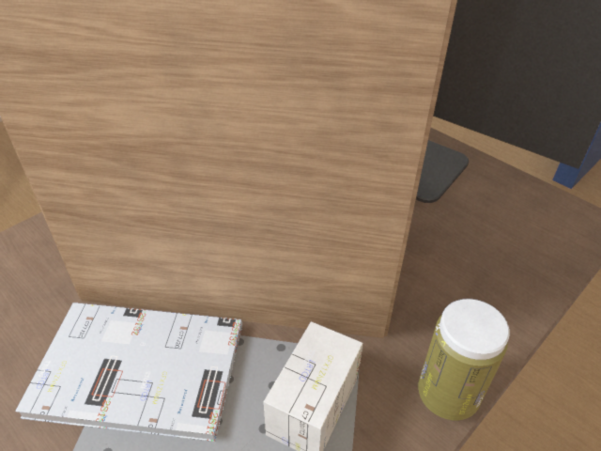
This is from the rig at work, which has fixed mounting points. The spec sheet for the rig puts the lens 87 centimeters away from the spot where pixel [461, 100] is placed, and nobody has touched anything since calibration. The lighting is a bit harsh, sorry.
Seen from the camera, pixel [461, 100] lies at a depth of 87 centimeters.
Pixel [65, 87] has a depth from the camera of 52.5 centimeters.
